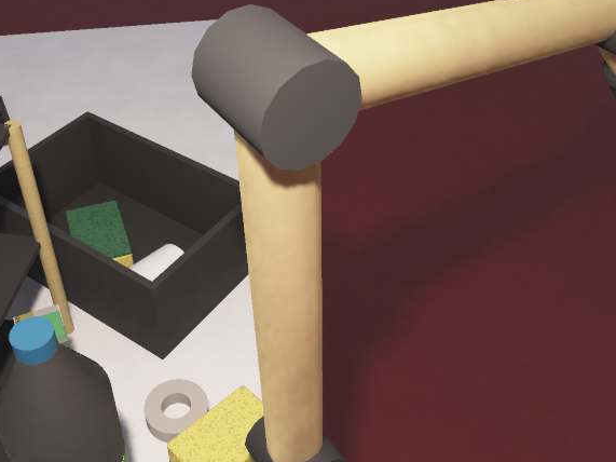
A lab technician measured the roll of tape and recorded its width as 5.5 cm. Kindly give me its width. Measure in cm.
5.5
